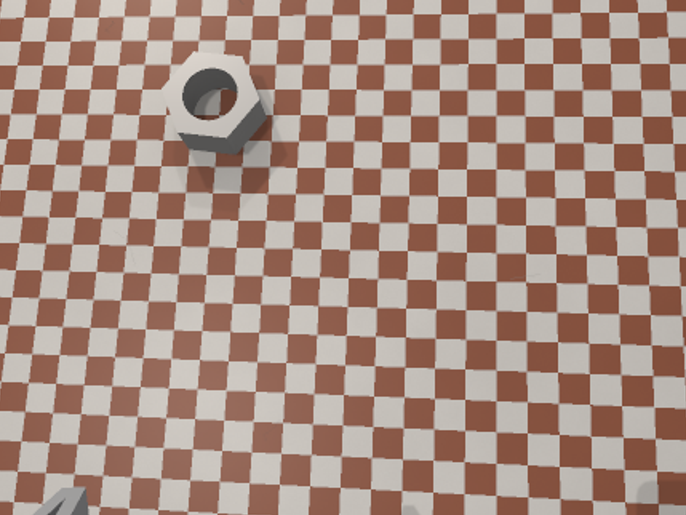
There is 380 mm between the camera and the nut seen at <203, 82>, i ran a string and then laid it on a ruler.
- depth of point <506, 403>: 345 mm.
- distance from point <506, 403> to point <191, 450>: 137 mm.
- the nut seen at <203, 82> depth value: 380 mm.
